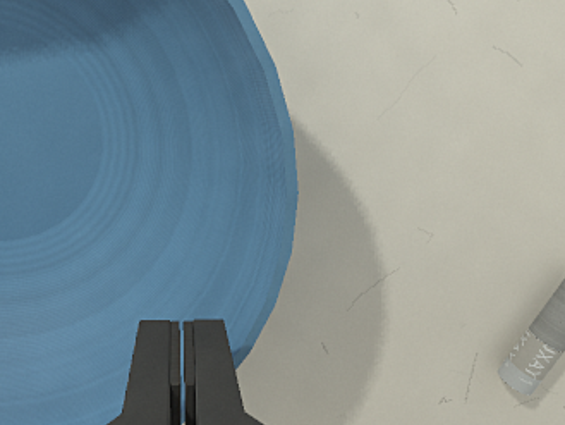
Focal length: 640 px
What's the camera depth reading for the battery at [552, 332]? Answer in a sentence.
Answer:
Along the camera's viewing axis, the battery at [552, 332] is 10.5 inches out.
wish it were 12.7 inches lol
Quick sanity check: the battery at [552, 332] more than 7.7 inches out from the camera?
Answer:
yes
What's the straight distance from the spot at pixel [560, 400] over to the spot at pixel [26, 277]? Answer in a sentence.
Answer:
The vector from the spot at pixel [560, 400] to the spot at pixel [26, 277] has a length of 8.9 inches.
